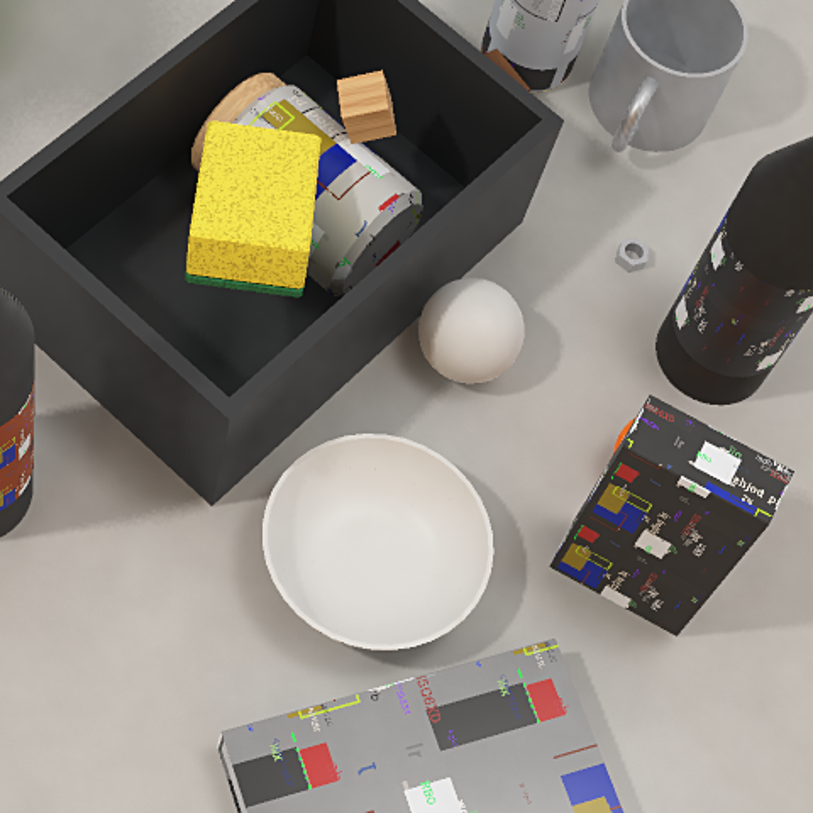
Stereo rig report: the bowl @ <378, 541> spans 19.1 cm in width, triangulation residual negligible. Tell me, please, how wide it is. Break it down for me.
True span ≈ 19.1 cm, as given
So the width is 19.1 cm.
